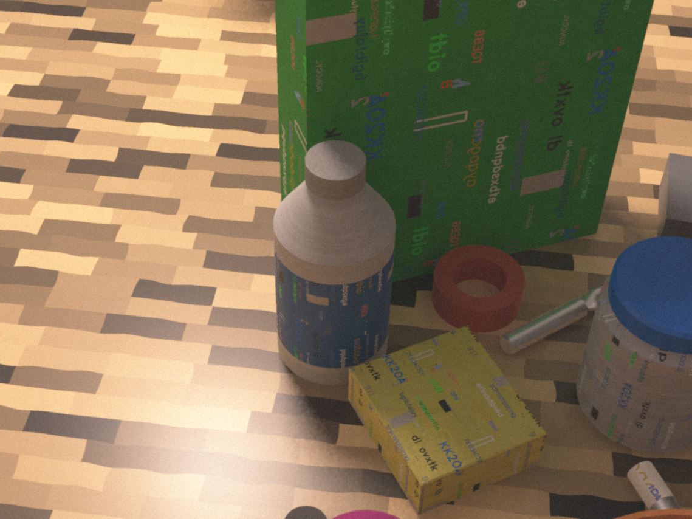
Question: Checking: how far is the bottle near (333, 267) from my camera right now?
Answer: Around 0.564 m.

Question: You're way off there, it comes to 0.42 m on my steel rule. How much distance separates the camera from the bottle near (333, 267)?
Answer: 0.42 m.

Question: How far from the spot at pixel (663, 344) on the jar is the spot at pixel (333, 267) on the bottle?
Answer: Around 0.122 m.

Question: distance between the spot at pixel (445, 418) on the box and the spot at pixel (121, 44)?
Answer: Around 0.316 m.

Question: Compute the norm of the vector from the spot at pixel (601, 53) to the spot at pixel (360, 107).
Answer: Around 0.103 m.

